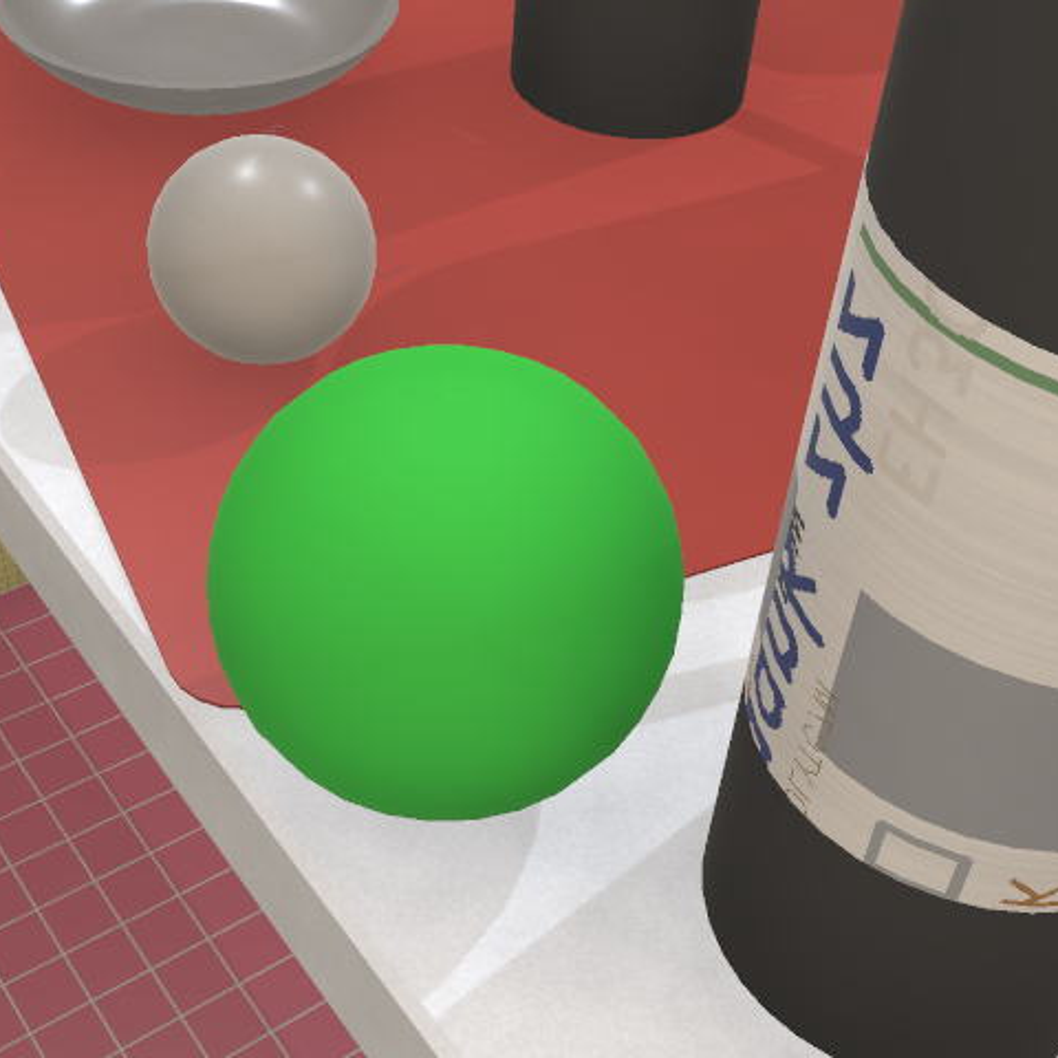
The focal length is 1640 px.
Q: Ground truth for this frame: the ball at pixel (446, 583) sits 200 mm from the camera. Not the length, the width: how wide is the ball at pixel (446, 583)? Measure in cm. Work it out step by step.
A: Depth ≈ 20.0 cm (your figure)
Opposite edges: (208, 584), (684, 584)
Apparent size = 684 - 208 = 476 px
Actual size = depth · apparent size / focal length = 20.0 · 476 / 1640 = 5.8 cm
